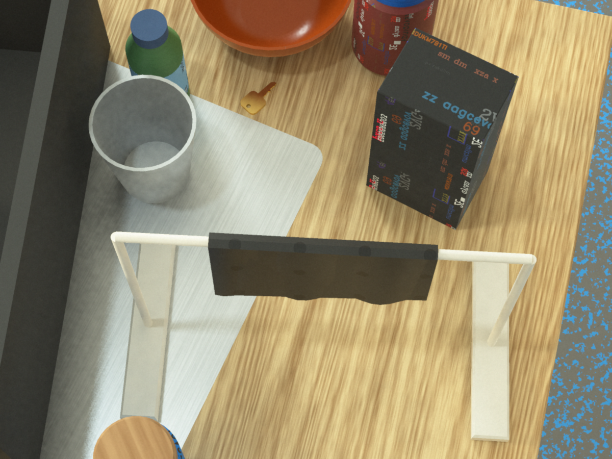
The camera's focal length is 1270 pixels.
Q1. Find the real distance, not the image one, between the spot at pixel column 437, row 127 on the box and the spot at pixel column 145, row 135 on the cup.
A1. Close to 29 centimetres.

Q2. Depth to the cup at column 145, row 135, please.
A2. About 111.9 centimetres from the camera.

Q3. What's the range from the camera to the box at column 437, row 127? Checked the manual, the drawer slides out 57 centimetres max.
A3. 95.5 centimetres from the camera.

